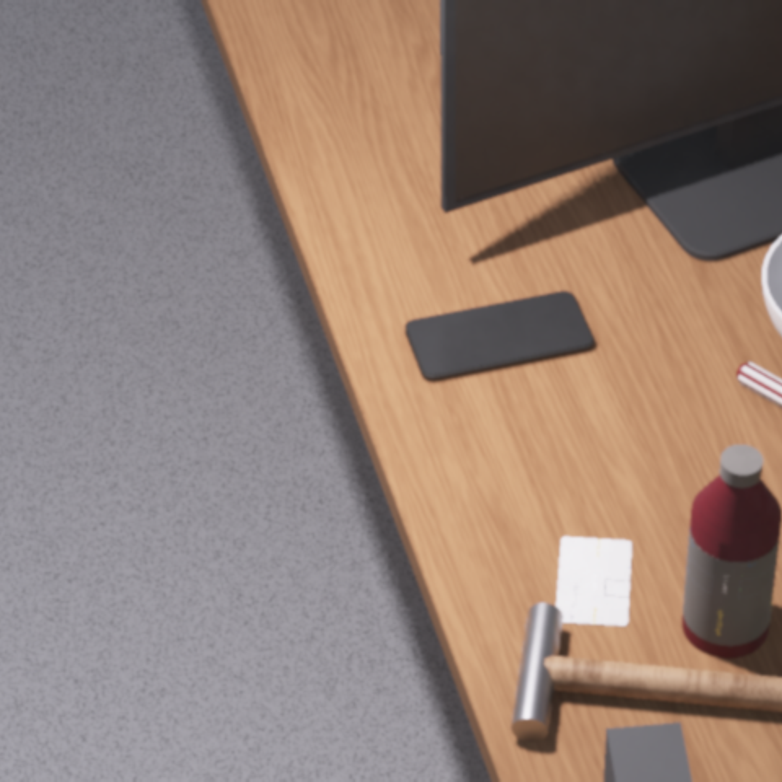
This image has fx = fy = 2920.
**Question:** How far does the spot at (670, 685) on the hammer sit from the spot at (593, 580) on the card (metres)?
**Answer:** 0.13 meters

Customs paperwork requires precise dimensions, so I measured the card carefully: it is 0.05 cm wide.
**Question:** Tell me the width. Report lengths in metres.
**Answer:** Roughly 0.05 meters. The 0.05 cm figure must have the wrong number or unit.

